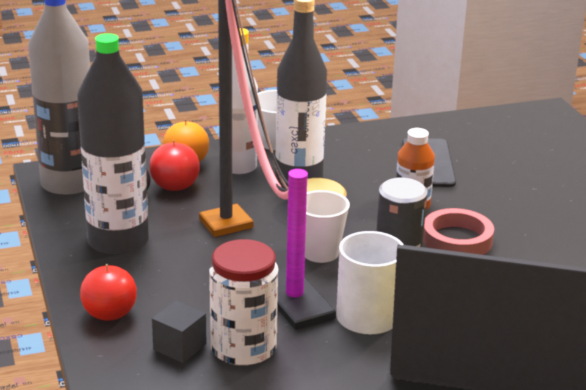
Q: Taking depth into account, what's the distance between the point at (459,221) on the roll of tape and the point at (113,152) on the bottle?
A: 1.7 feet
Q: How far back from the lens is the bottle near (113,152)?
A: 5.3 feet
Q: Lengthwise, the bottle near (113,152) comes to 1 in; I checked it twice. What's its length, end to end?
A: I think there's been a mix-up: it looks like 1 foot, not 1 in.
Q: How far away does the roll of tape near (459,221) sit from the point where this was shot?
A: 5.9 feet
